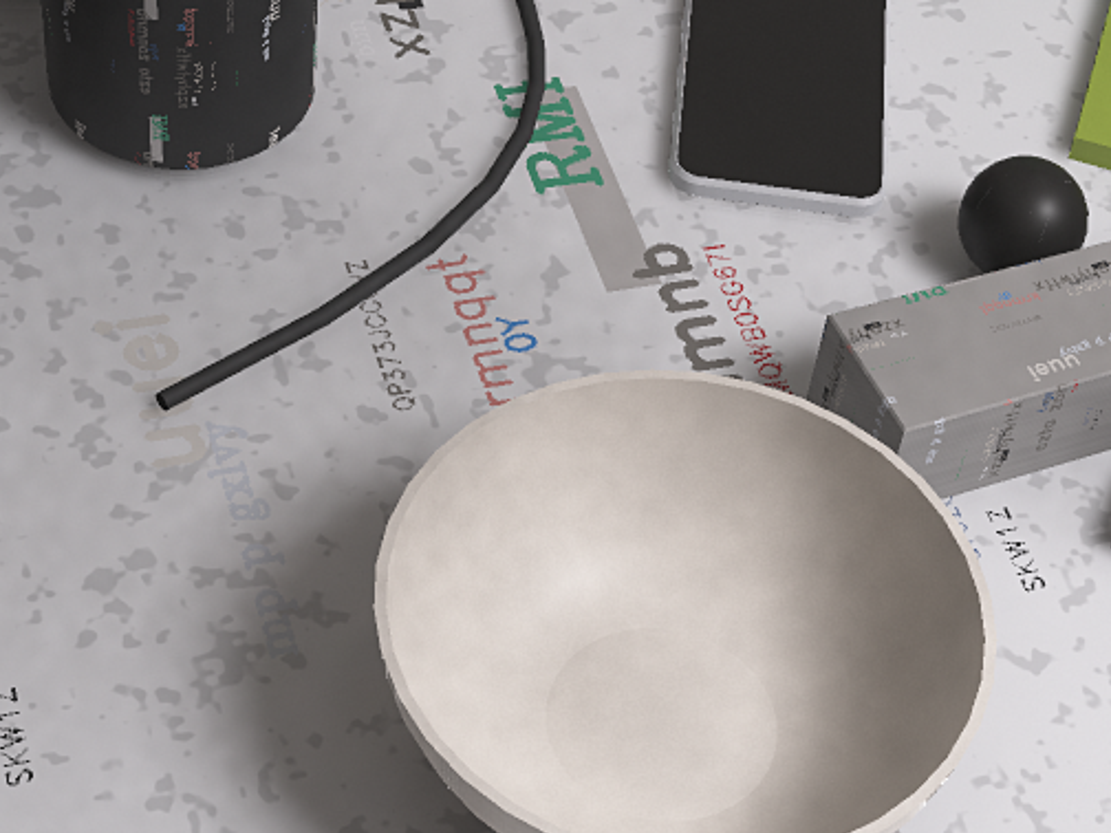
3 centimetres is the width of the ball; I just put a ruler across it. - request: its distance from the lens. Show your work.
True size = 3.0 cm (given)
Edges: (959, 225), (1080, 193)
Apparent size = sqrt((1080 - 959)^2 + (225 - 193)^2) = 125 px
Focal length ≈ 2590 px
Distance from the camera = focal length * true size / apparent size = 2590 * 3.0 / 125 = 62.2 cm
